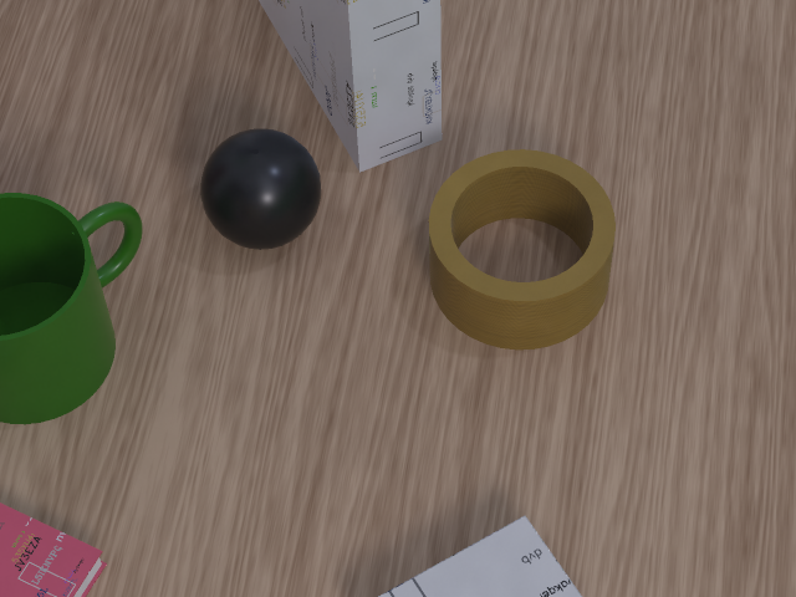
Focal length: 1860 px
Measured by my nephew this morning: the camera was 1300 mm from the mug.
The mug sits 1300 mm from the camera.
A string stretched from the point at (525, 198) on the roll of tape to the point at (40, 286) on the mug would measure 345 mm.
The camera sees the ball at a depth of 1254 mm.
